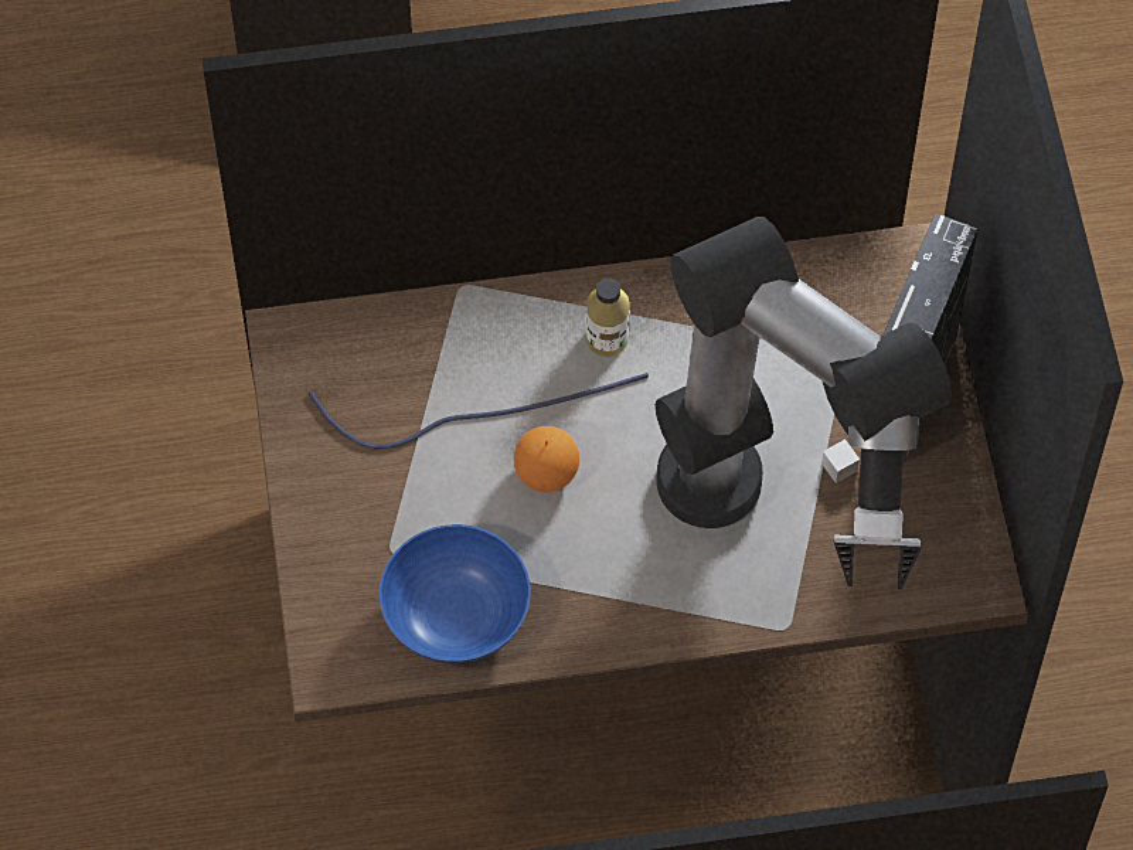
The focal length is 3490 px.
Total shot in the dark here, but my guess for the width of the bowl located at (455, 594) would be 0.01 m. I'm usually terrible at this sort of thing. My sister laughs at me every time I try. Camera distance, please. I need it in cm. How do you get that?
Physical size ≈ 18.4 cm
Edge pixels: (380, 593), (530, 593)
Size in pixels = 530 − 380 = 150 px
Depth = focal length × physical size ÷ size in pixels = 3490 × 18.4 ÷ 150 = 428.1 cm
